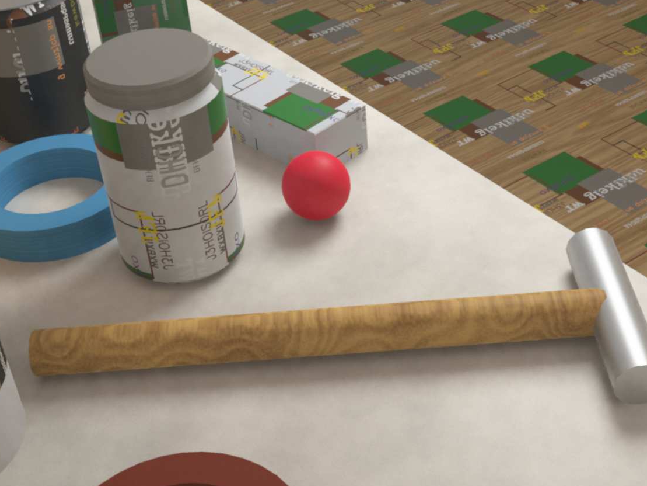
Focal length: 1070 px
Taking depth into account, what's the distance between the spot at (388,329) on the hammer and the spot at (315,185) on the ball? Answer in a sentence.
They're about 0.123 m apart.

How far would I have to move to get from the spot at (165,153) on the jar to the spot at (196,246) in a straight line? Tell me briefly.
Somewhere around 0.065 m.

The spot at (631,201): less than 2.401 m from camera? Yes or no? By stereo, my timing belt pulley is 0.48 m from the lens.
Yes

